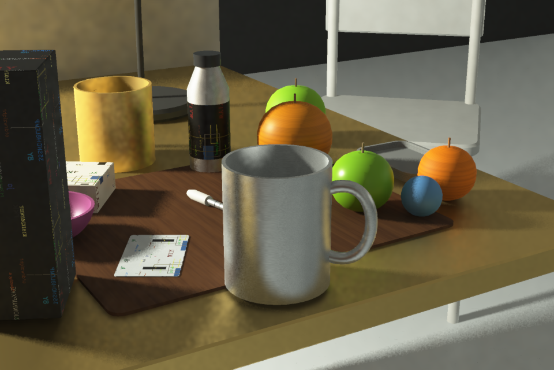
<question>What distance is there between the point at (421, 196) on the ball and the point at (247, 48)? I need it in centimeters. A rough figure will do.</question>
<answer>401</answer>
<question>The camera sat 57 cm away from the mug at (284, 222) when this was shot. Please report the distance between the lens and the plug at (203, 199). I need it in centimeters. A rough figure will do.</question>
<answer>77</answer>
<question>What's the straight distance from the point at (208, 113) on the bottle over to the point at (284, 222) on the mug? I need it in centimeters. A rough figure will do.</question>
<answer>30</answer>
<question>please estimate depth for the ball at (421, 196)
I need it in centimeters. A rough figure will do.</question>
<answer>72</answer>
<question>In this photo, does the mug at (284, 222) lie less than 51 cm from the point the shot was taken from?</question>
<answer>No</answer>
